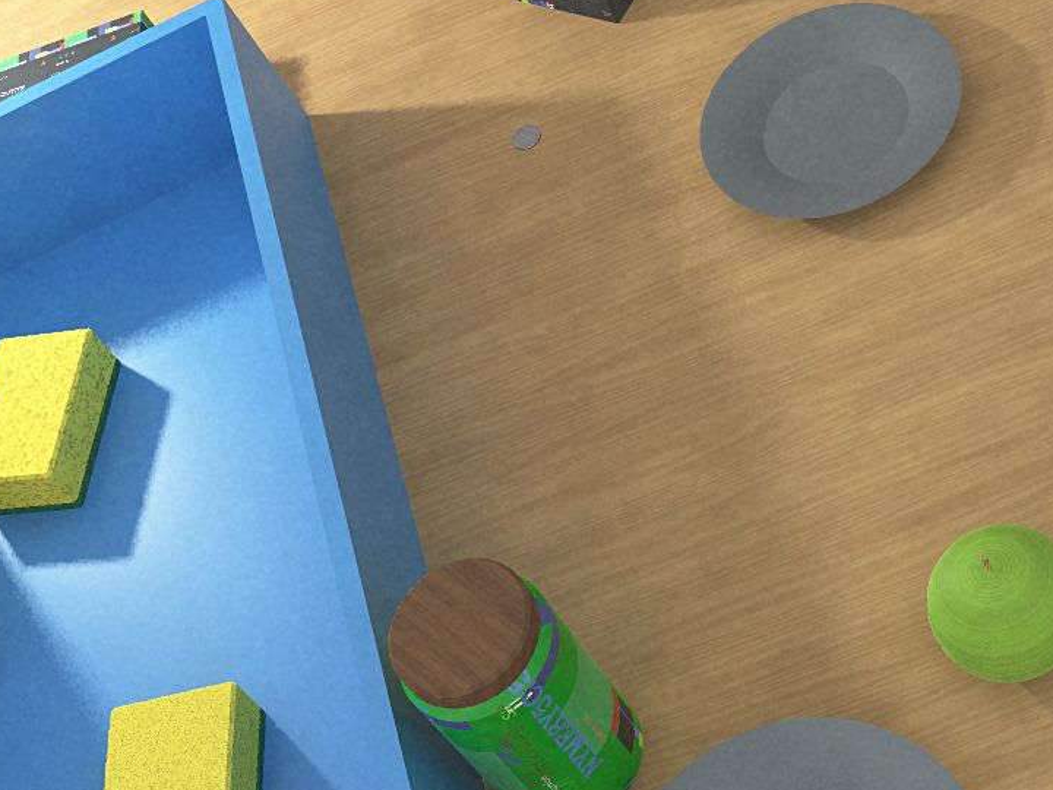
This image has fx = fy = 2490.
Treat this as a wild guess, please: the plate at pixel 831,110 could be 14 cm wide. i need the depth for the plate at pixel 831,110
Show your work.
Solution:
Actual size ~ 15.4 cm
Opposite edges: (708, 171), (953, 49)
Apparent size = sqrt((953 - 708)**2 + (171 - 49)**2) = 274 px
Distance = focal length * actual size / apparent size = 2490 * 15.4 / 274 = 139.9 cm
